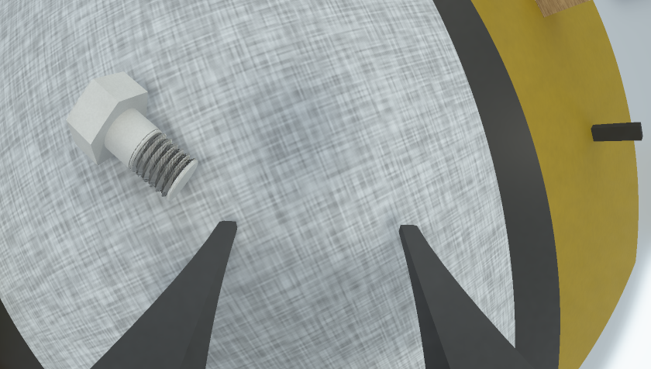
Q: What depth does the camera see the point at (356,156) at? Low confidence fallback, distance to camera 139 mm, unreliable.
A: That's 135 mm.
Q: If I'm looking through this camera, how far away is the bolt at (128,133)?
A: 84 mm or so.
